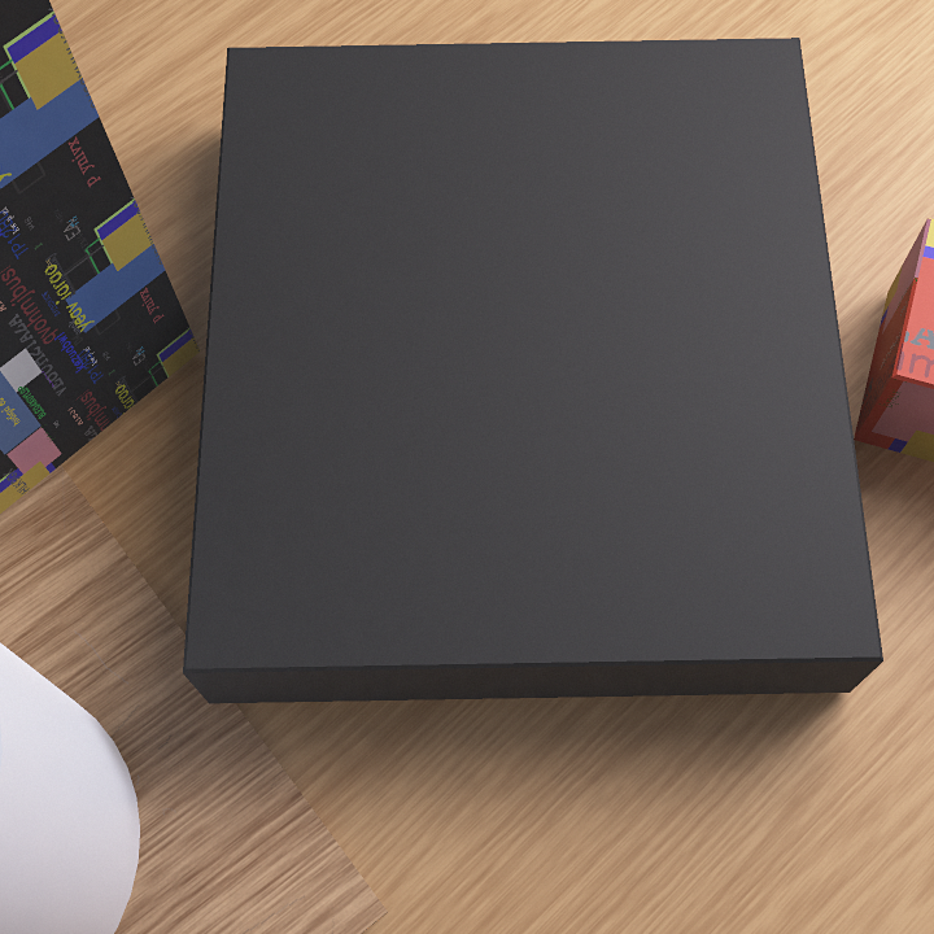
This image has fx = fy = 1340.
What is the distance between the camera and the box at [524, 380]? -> Around 0.32 m.
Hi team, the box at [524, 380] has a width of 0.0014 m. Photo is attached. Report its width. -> Roughly 0.153 m. The 0.0014 m figure must have the wrong number or unit.
